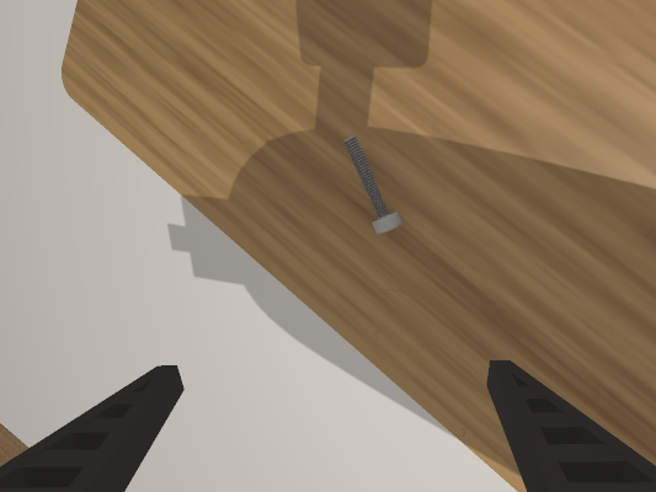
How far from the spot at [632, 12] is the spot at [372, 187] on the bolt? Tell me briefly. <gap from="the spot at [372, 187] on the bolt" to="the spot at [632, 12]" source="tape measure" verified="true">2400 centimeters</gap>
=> I think there's been a mix-up: it looks like 8.3 centimeters, not 2400 centimeters.
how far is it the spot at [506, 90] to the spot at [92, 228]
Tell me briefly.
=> About 19.9 centimeters apart.
